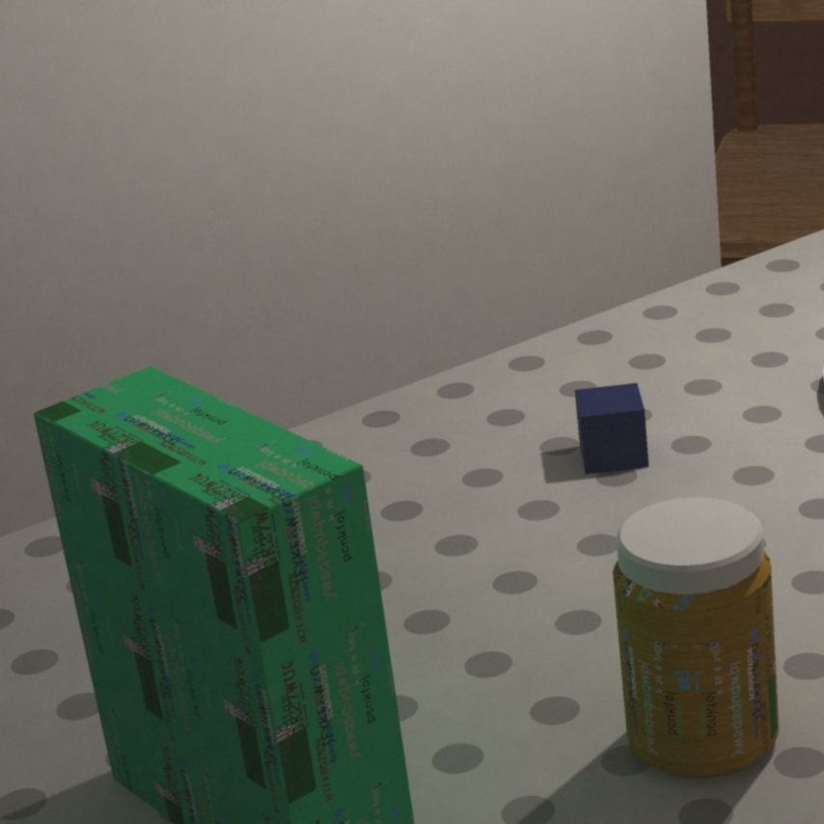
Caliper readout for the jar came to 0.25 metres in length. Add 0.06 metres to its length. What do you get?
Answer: Going by the figure you gave, it's 0.31 metres.
